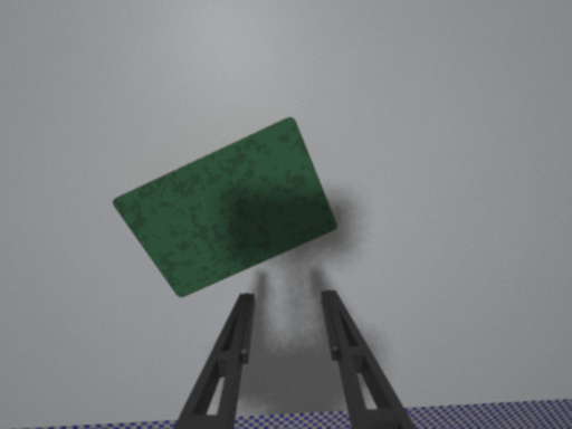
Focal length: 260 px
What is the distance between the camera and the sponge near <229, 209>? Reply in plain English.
Estimated at 122 mm.
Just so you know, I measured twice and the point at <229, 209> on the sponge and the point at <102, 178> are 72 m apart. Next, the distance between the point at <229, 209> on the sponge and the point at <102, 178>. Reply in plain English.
Roughly 72 mm. The 72 m figure must have the wrong number or unit.
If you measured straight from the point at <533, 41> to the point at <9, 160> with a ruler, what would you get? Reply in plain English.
That's roughly 269 mm.
